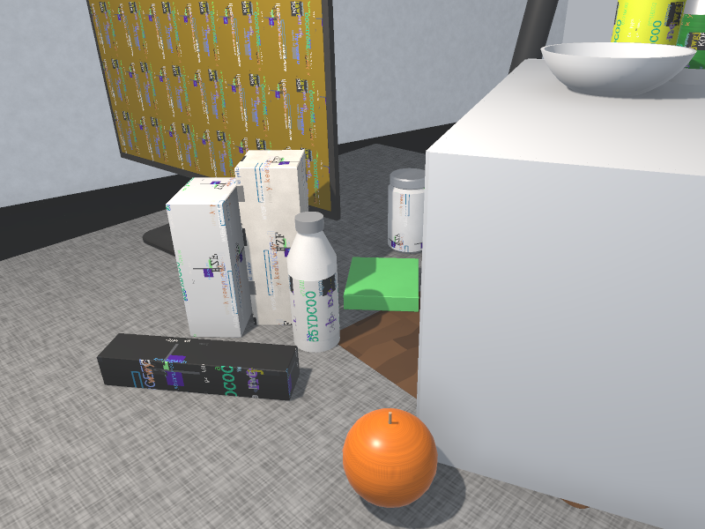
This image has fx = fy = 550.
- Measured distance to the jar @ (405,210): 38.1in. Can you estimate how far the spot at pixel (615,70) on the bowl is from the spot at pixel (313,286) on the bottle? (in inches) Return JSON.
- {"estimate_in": 16.4}
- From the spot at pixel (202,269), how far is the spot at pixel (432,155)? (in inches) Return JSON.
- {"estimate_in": 16.3}
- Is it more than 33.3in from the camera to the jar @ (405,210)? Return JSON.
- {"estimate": true}
